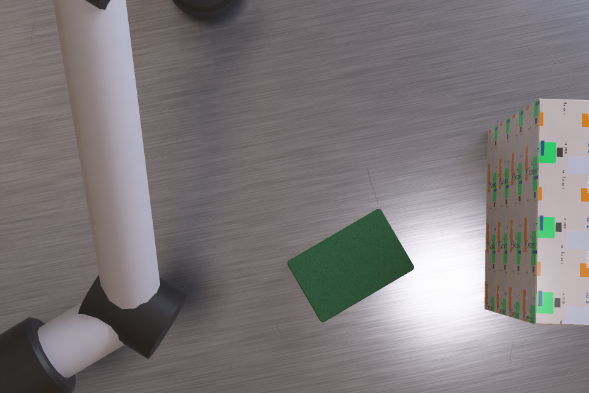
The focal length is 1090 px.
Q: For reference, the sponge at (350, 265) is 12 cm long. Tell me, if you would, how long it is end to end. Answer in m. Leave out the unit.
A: 0.12
